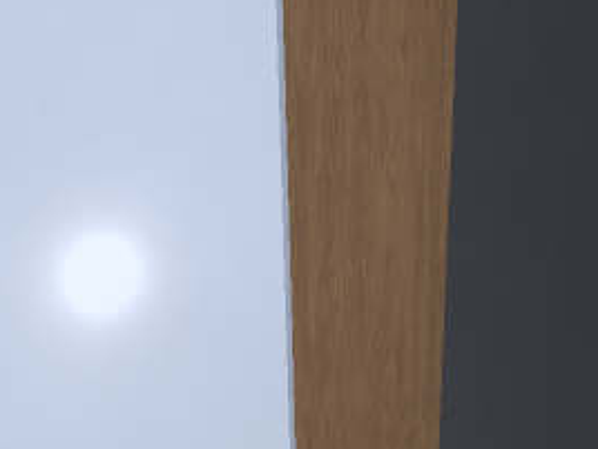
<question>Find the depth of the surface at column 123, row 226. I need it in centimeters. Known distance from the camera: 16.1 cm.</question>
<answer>16.1 cm</answer>
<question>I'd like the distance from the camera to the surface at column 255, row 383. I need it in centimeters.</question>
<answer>roughly 17.5 cm</answer>
